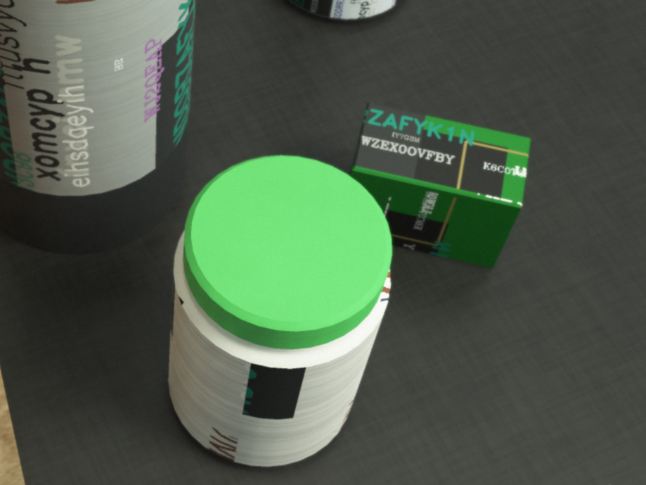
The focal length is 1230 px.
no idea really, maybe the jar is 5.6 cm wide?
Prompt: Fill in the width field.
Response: around 6.4 cm

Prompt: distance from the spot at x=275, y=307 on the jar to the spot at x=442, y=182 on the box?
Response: around 12.6 cm

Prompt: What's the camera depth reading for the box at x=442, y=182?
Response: around 44.9 cm

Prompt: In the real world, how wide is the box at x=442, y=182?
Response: around 6.3 cm

